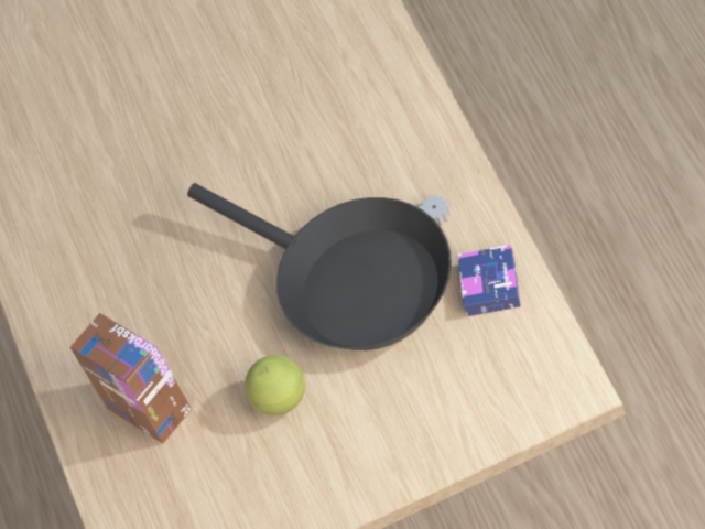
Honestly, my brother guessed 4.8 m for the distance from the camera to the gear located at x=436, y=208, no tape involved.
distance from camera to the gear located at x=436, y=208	3.5 m
